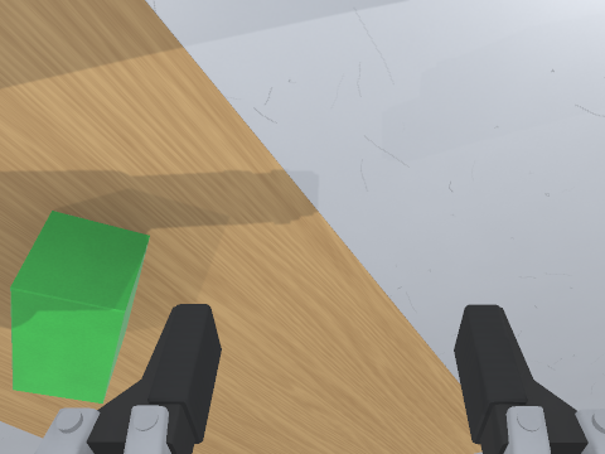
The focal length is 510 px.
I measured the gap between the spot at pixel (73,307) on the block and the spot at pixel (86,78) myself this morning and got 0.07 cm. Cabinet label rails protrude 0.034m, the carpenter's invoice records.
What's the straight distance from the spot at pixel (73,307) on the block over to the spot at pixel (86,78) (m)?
That 0.07 cm doesn't fit this picture. I'd estimate 0.07m.
